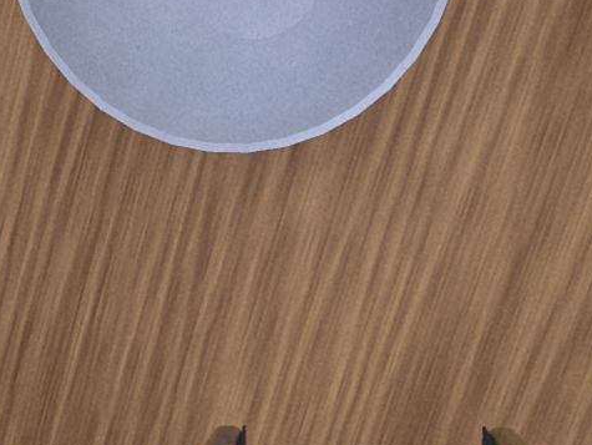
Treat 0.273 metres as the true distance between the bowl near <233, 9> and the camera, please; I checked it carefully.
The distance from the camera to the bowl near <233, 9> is 0.273 metres.
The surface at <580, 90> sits 0.273 metres from the camera.
